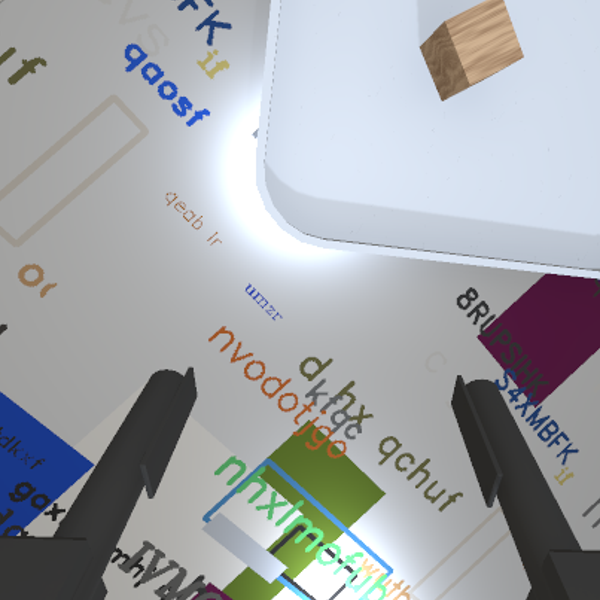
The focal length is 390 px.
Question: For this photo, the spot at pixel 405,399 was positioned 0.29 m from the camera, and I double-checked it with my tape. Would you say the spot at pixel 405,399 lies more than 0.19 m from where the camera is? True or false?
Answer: True

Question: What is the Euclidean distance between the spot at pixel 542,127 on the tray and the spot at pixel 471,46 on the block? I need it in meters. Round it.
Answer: 0.09 m

